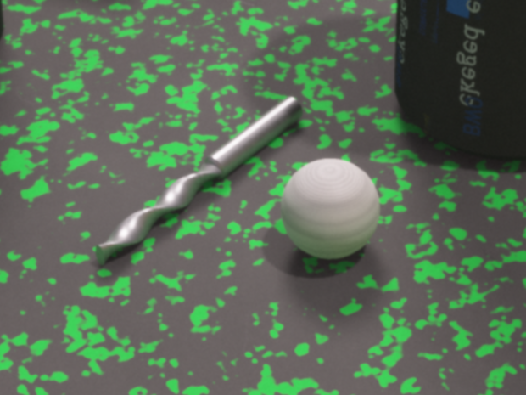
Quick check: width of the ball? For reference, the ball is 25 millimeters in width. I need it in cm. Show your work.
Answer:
Physical size: about 2.5 cm (given)
So the width is 2.5 cm.
